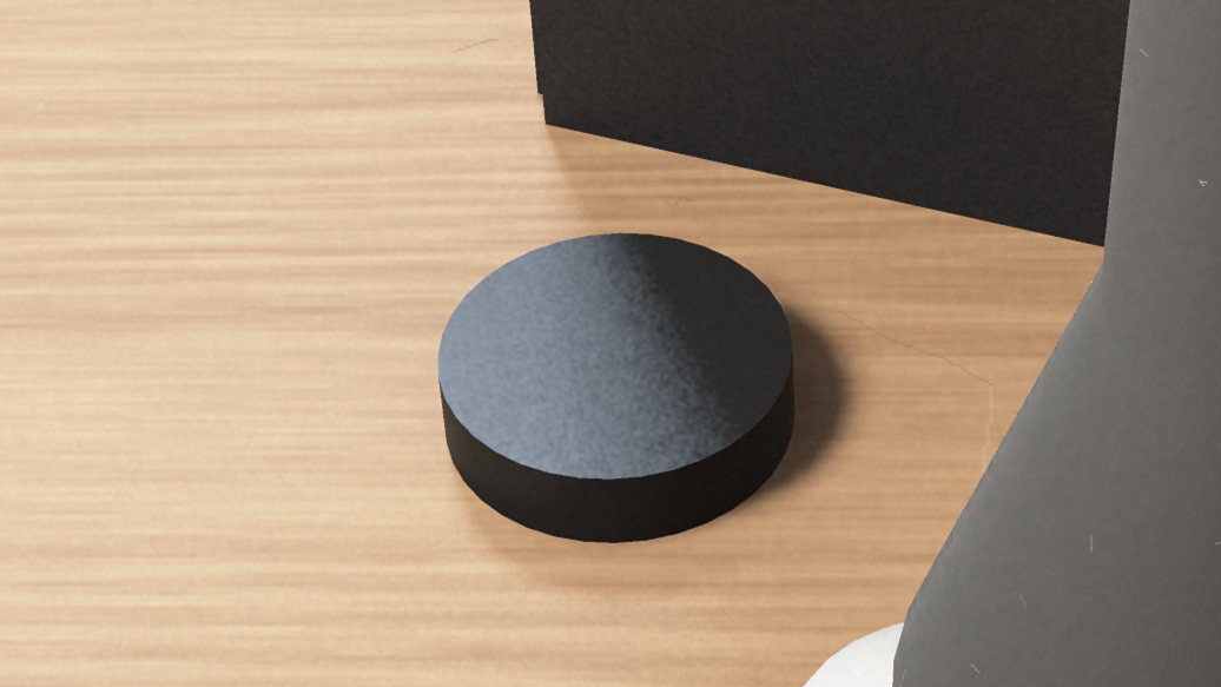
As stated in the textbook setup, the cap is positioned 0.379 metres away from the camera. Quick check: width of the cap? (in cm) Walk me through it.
Distance from the camera = 37.9 cm (your figure)
Endpoints: (441, 402), (793, 373)
Span in the image = √((793 - 441)² + (402 - 373)²) = 353 px
Focal length ≈ 4010 px
True span = distance from the camera × span in the image / focal length = 37.9 × 353 / 4010 = 3.3 cm
